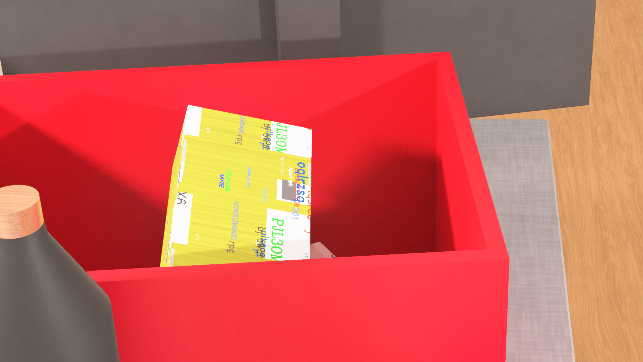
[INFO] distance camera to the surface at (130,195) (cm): 109.3
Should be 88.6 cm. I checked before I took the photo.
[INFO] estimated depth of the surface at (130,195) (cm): 88.6
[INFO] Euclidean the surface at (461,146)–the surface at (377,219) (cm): 17.4
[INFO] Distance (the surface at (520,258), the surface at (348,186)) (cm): 15.5
